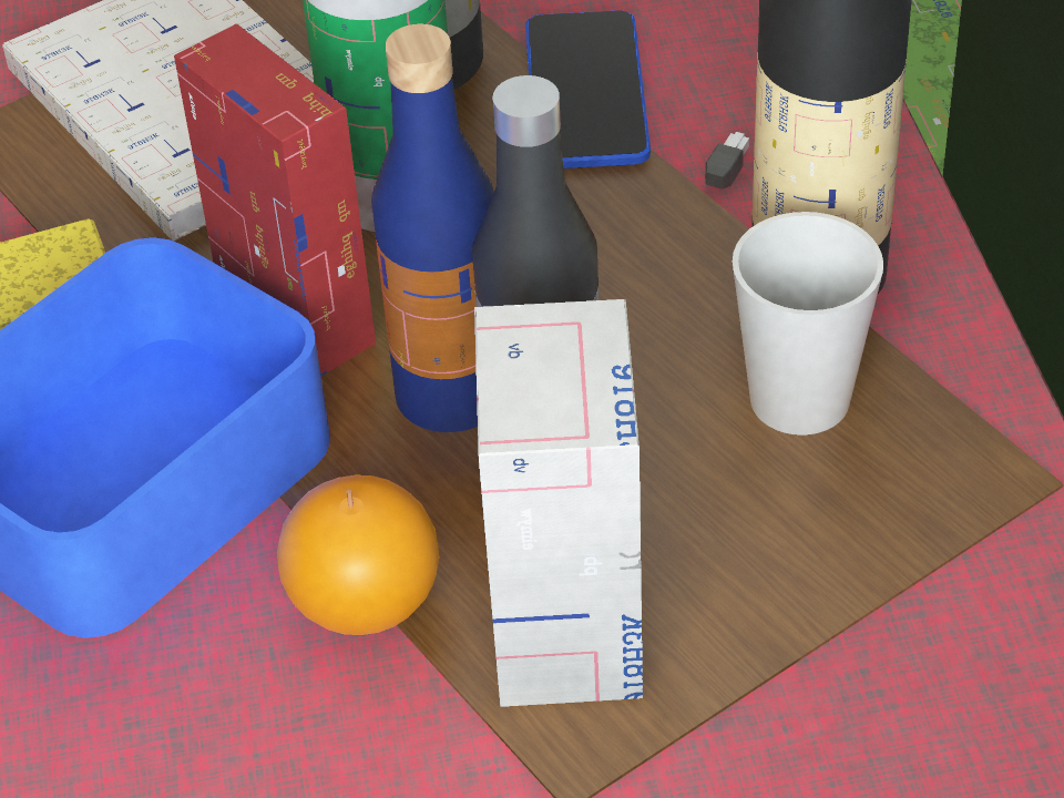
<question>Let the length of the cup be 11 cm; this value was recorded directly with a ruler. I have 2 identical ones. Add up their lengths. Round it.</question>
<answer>22 cm</answer>
